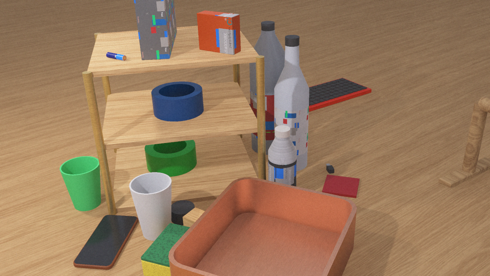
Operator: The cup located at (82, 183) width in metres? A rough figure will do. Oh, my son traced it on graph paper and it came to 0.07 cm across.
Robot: About 0.07 metres, going by the photo. Is 0.07 cm a typo?
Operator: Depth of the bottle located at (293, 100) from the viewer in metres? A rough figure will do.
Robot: 1.05 metres
